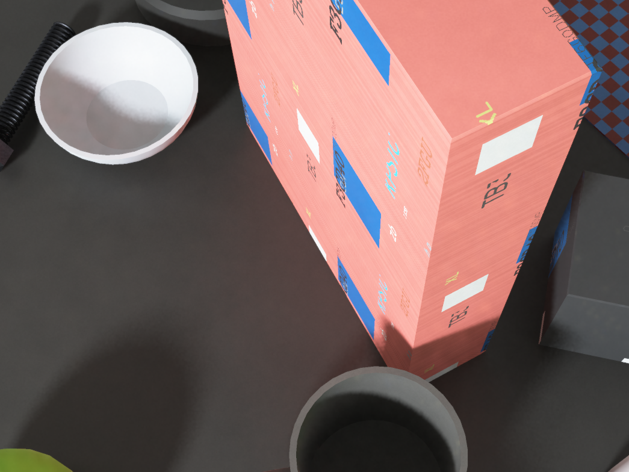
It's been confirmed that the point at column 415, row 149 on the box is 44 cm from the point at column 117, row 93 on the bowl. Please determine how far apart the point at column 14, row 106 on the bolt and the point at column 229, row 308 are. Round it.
About 23 cm.
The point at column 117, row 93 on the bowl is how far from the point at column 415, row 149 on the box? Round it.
44 cm.
